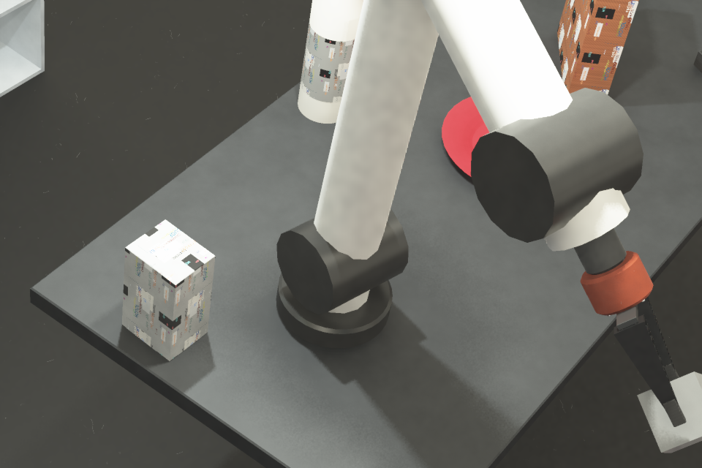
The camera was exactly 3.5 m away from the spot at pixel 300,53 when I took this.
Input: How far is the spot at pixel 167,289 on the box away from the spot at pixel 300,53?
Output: approximately 1.78 m
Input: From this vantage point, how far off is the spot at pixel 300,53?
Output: 3.5 m
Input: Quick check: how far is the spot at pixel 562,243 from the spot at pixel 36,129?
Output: approximately 1.97 m
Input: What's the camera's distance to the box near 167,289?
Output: approximately 1.79 m
